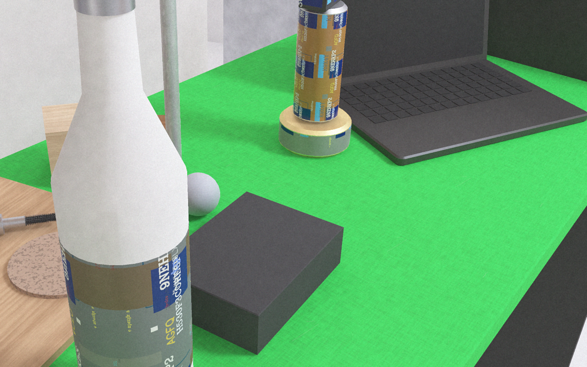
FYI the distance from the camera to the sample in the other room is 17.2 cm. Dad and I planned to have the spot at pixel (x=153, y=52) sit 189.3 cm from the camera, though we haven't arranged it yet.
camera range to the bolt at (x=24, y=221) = 64.6 cm
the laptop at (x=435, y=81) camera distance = 99.2 cm
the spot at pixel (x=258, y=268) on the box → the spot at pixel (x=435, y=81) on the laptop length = 52.4 cm
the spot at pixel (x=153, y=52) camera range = 139.3 cm
